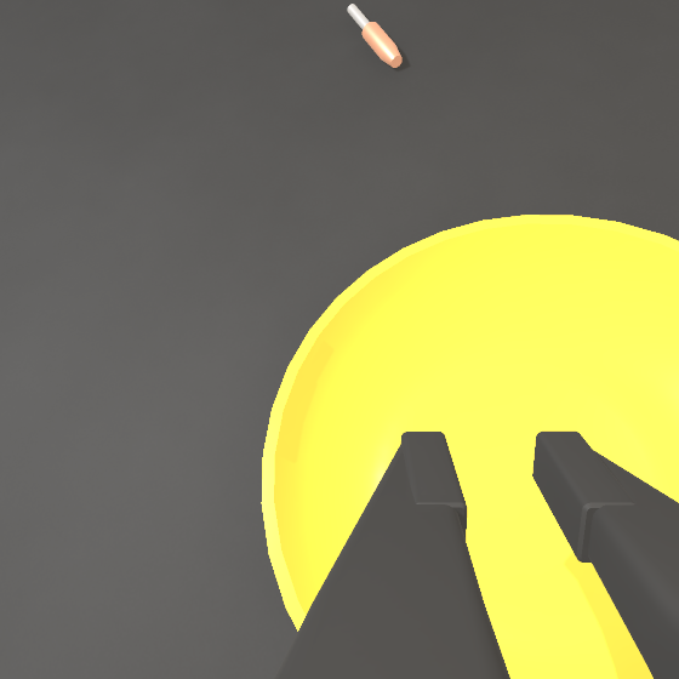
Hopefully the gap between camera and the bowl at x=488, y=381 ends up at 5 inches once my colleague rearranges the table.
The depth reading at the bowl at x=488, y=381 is 6 inches.
